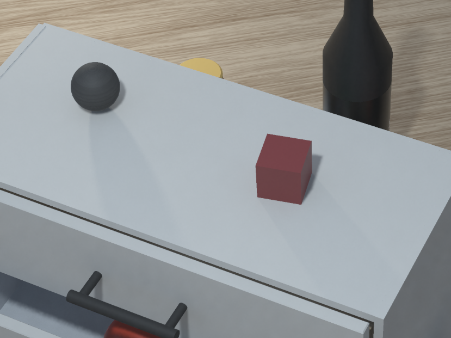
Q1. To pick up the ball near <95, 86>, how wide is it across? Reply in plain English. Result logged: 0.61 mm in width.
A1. 0.61 mm can't be right. It looks like about 41 mm.

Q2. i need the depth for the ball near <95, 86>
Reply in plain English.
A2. Looks like 1238 mm.

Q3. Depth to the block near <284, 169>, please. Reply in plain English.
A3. Around 1164 mm.

